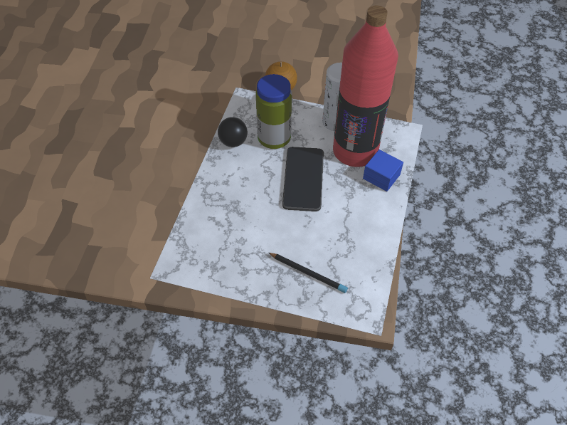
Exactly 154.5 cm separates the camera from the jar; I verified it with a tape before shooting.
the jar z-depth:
154.5 cm.
